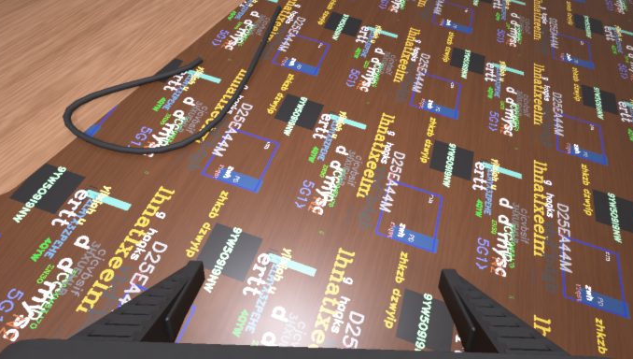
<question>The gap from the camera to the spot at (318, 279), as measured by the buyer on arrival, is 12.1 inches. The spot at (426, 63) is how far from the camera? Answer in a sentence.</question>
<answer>That's 19 inches.</answer>
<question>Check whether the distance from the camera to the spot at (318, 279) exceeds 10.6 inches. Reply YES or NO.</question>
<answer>YES</answer>
